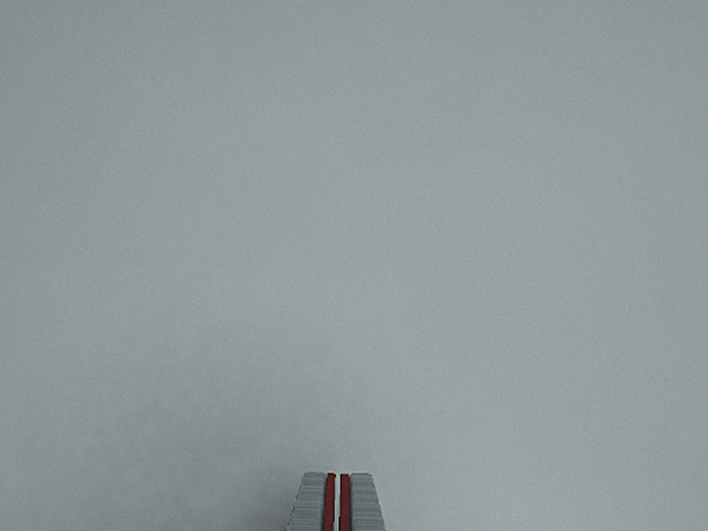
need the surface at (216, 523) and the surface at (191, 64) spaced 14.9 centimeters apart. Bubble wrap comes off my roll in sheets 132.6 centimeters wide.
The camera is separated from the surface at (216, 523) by 16.3 centimeters.
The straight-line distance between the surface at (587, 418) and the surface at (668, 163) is 11.1 centimeters.
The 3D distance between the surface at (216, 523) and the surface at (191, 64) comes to 18.9 centimeters.
